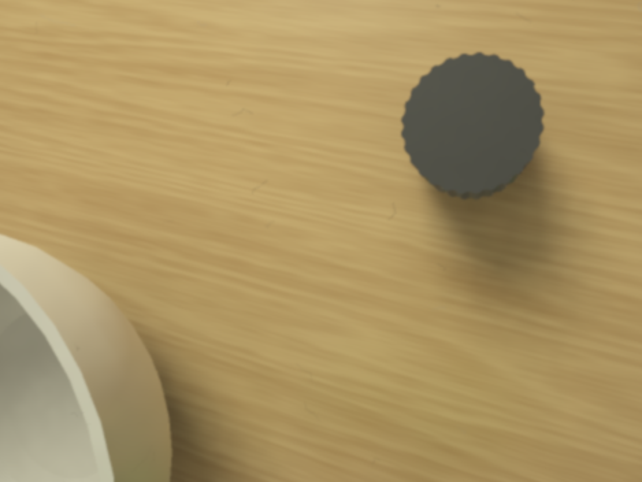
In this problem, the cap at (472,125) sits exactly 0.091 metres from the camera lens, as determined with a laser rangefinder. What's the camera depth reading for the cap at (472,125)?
0.091 metres
